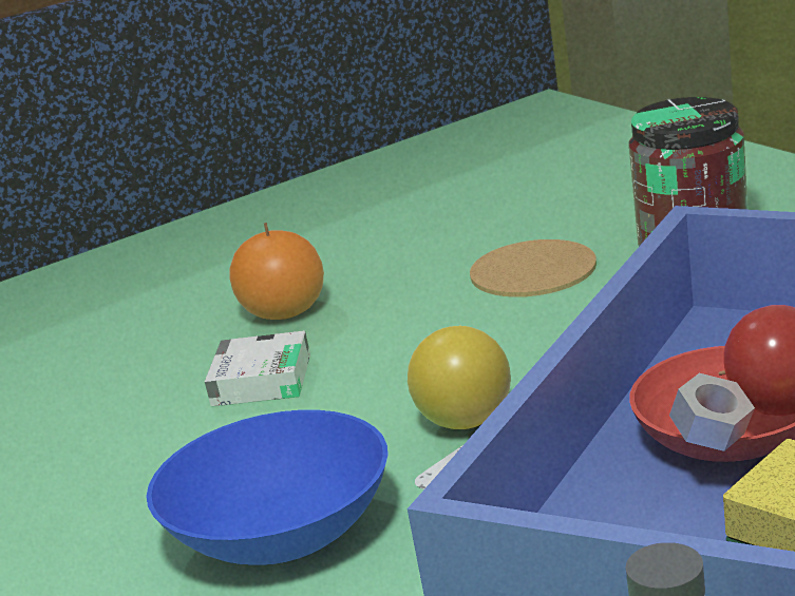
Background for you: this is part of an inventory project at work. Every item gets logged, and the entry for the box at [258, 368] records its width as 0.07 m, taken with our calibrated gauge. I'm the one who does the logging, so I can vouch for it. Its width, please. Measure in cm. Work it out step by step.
Real size ≈ 7.0 cm (given)
Answer: 7.0 cm
